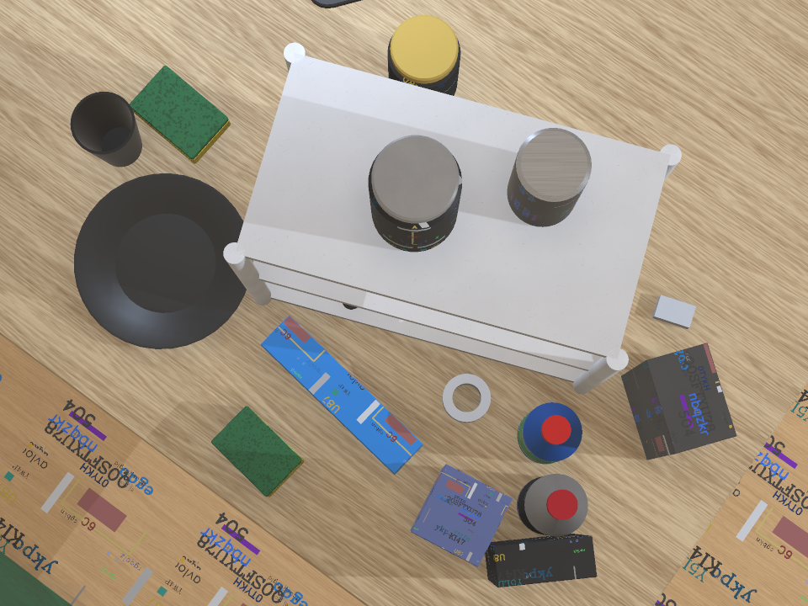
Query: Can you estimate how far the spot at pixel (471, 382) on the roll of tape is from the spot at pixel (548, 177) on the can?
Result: approximately 1.4 ft
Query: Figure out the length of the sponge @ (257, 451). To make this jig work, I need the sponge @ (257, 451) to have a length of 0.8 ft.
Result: approximately 0.3 ft
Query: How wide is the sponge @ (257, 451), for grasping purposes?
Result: approximately 0.2 ft
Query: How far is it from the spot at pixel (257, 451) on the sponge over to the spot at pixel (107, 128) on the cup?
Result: approximately 1.3 ft
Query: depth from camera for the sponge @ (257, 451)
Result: approximately 5.3 ft
